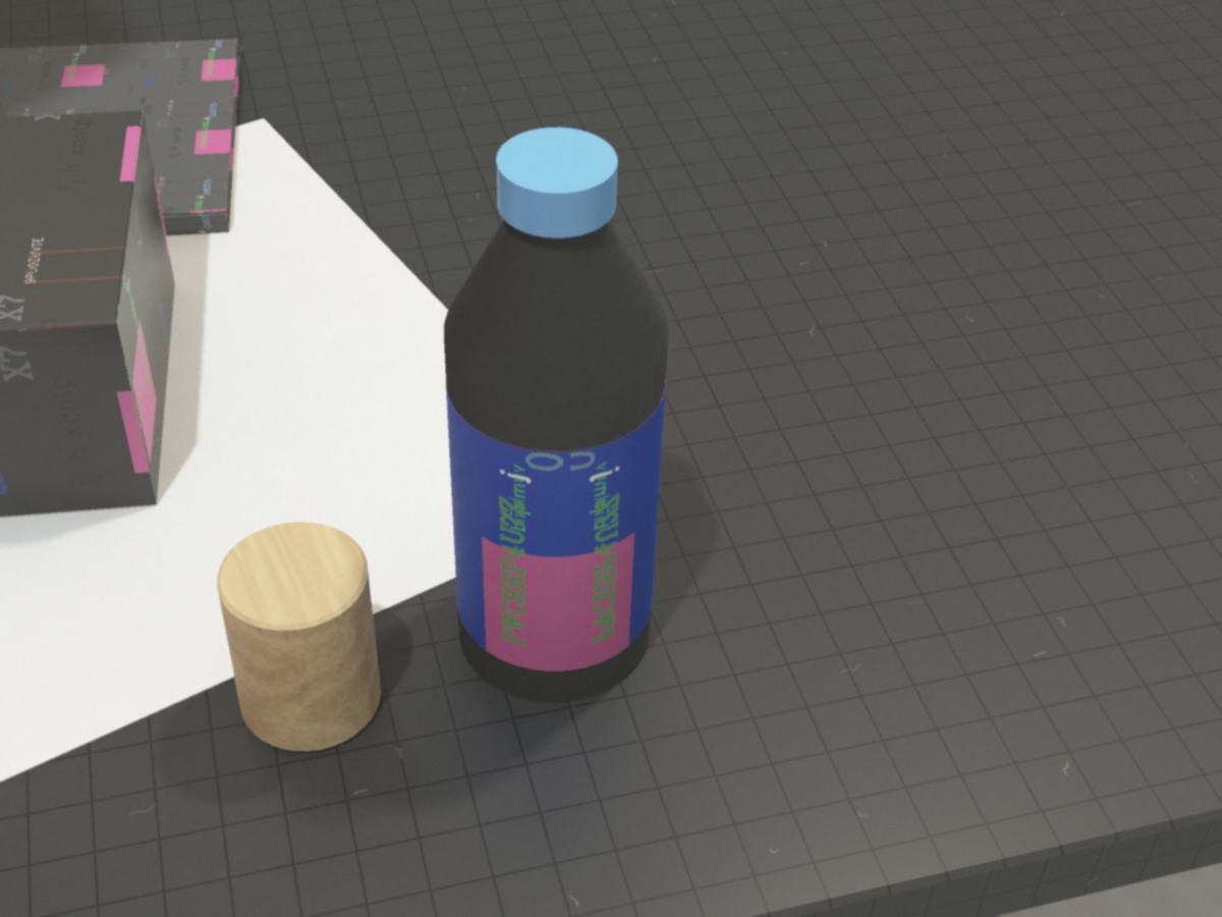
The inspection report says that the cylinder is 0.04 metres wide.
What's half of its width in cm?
2 cm.

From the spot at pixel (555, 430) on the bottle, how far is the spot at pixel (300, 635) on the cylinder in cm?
9.1 cm.

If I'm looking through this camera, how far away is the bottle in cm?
42.6 cm.

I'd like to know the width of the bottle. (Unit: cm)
5.7 cm.

